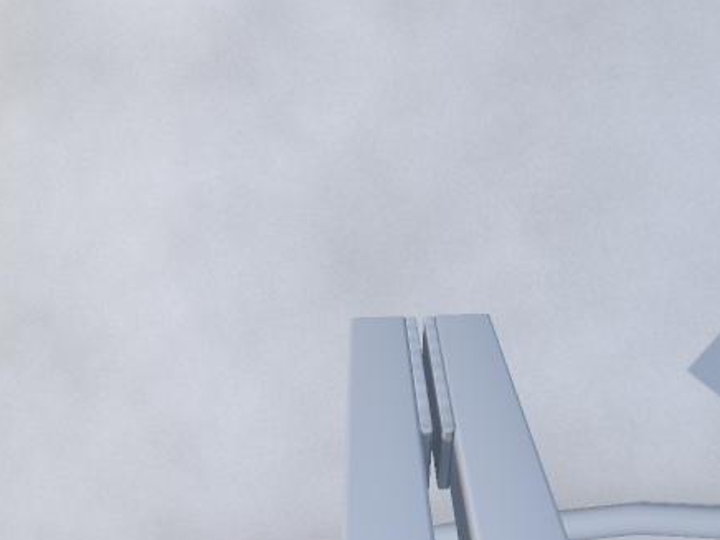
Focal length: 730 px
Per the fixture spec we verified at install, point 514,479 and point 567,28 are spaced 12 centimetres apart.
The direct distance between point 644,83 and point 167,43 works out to 12 centimetres.
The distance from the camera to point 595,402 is 17 centimetres.
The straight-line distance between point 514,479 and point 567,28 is 12 centimetres.
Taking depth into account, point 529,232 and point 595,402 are 4 centimetres apart.
